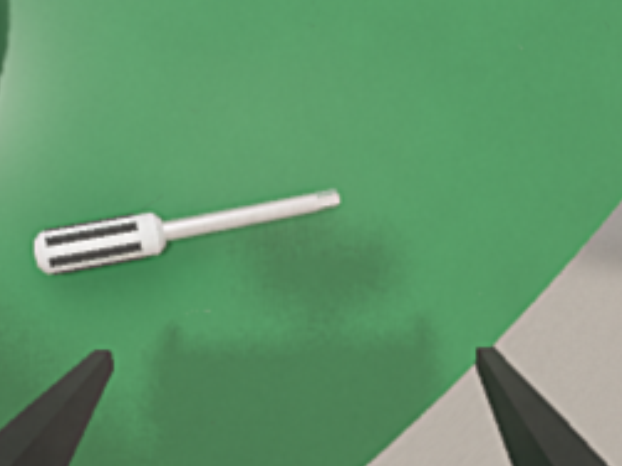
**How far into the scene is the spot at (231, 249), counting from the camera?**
About 258 mm.

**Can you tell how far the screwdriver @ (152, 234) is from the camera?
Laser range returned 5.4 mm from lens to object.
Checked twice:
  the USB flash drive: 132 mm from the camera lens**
5.4 mm can't be right. It looks like about 228 mm.

